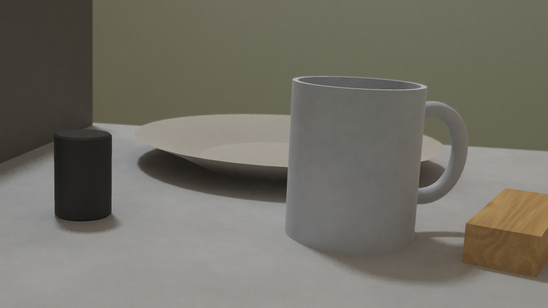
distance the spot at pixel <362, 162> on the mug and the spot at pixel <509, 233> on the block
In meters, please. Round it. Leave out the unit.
0.08

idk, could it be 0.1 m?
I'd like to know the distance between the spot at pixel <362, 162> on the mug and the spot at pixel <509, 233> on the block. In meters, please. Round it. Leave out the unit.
0.08

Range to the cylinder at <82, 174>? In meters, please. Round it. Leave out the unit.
0.43

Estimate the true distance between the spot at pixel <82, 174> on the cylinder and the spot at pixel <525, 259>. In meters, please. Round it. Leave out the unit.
0.25

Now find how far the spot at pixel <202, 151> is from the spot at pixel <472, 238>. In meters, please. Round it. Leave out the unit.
0.31

